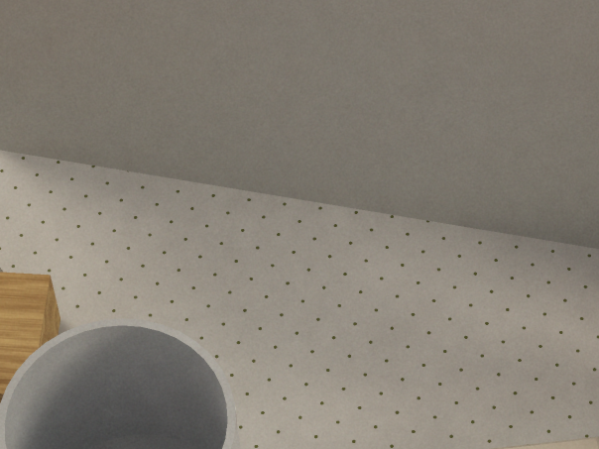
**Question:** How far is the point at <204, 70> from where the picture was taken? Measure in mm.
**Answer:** 1011 millimetres

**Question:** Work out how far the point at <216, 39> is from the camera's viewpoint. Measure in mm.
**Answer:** 991 millimetres

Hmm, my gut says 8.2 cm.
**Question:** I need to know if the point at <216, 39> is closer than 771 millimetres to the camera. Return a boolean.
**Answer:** false

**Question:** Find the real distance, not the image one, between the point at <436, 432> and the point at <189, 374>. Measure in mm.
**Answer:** 115 millimetres

